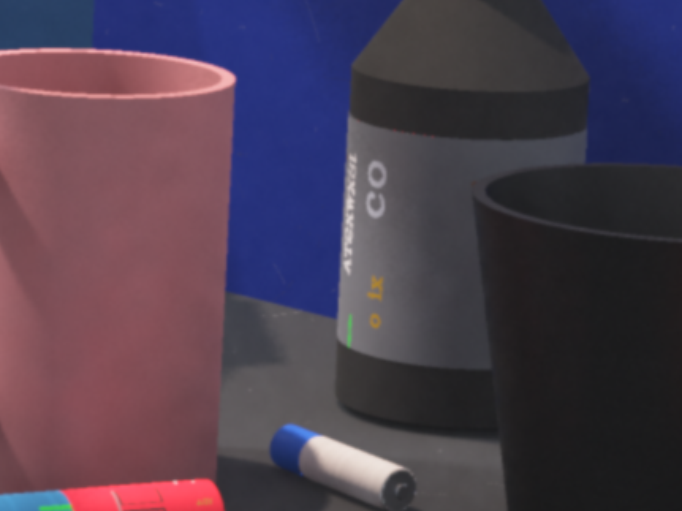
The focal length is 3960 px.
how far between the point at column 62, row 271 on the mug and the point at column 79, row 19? 638 mm.
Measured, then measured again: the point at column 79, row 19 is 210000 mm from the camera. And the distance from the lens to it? 210000 mm can't be right. It looks like about 1517 mm.
